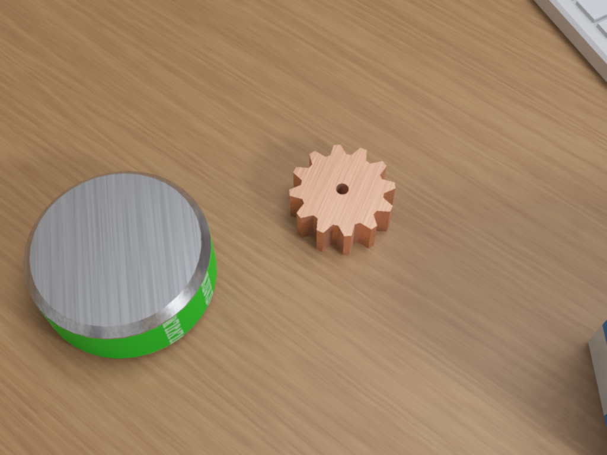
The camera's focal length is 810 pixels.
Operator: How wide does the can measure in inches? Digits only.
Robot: 3.3
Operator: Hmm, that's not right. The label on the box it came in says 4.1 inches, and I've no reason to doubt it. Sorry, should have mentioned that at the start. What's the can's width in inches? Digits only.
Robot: 4.1
